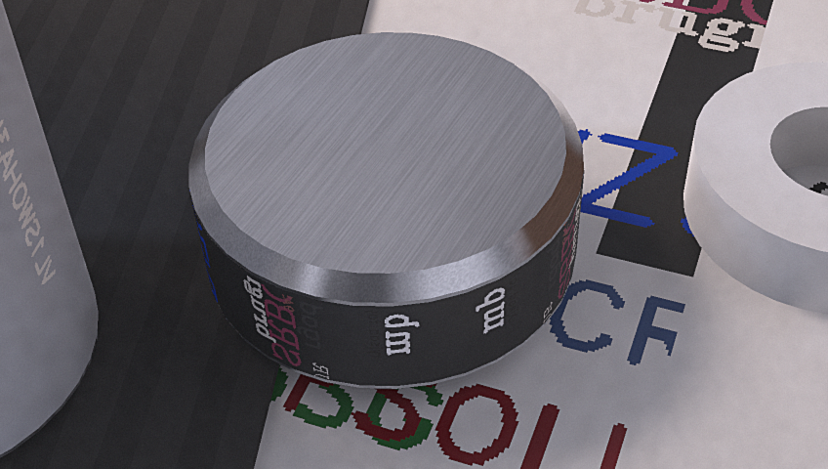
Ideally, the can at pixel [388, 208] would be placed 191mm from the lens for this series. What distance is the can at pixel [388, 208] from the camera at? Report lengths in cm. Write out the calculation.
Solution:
True span ~ 8.0 cm
Opposite edges: (193, 210), (580, 210)
Apparent span = 580 - 193 = 387 px
Focal length ~ 1240 px
Depth = focal length * true span / apparent span = 1240 * 8.0 / 387 = 25.6 cm
